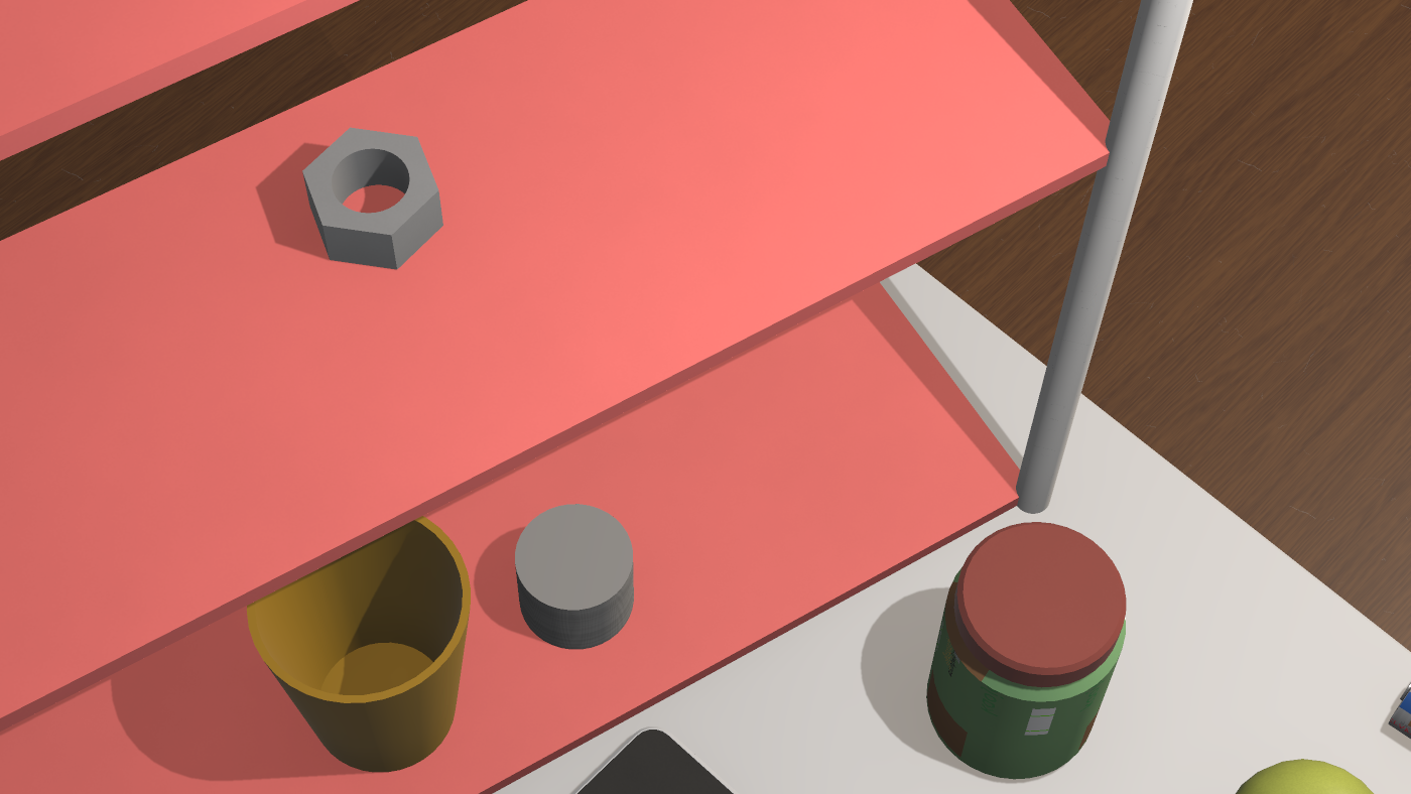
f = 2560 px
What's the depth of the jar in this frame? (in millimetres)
About 924 mm

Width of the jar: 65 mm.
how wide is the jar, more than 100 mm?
No

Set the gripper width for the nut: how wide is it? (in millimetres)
About 40 mm

